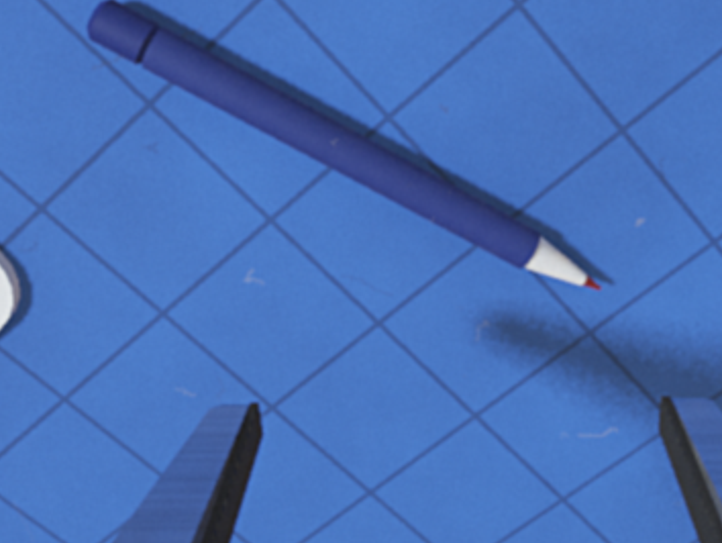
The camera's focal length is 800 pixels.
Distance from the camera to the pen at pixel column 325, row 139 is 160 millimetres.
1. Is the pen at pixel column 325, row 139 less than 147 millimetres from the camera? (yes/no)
no
